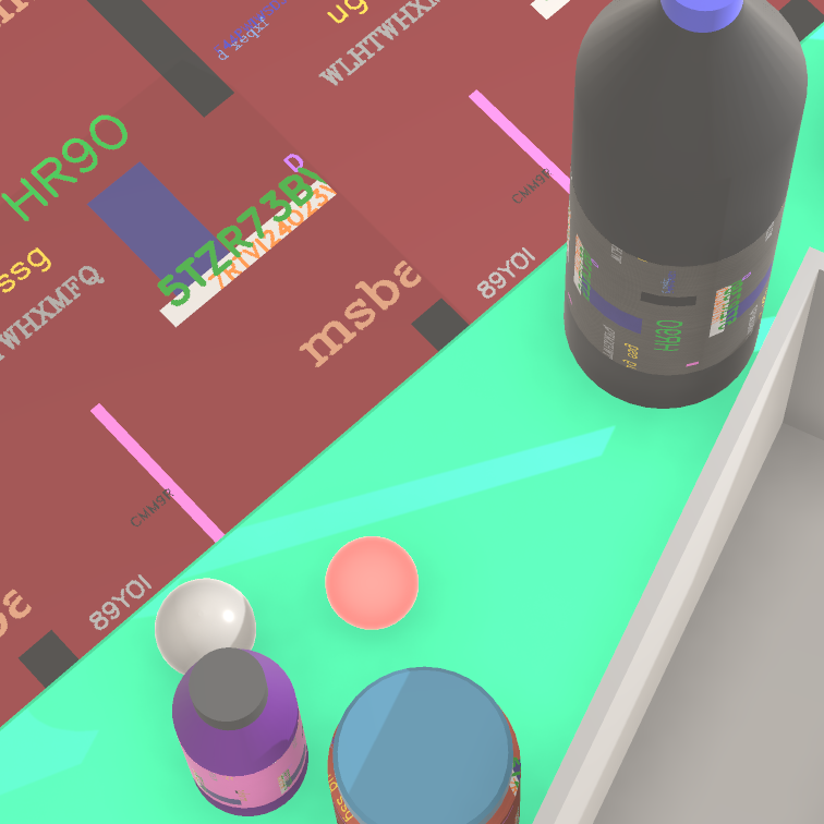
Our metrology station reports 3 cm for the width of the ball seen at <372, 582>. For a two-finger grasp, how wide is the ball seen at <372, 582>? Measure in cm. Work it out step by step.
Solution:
Real span ~ 3.0 cm (given)
There's nothing to calculate: the width is 3.0 cm.
